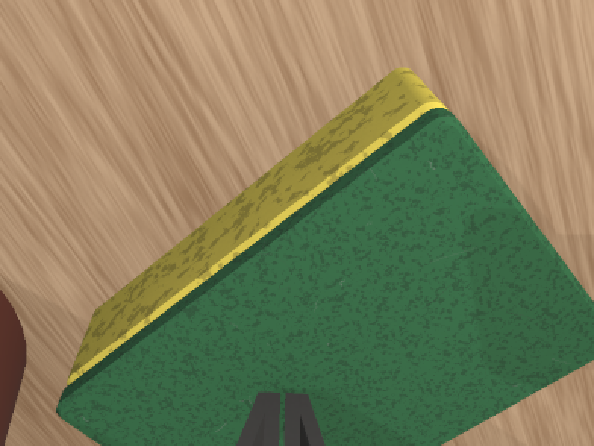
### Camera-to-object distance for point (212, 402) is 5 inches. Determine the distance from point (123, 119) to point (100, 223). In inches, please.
approx. 1.1 inches

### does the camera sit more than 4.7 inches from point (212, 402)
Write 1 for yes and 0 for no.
1

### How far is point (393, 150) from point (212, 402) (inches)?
approx. 2.6 inches

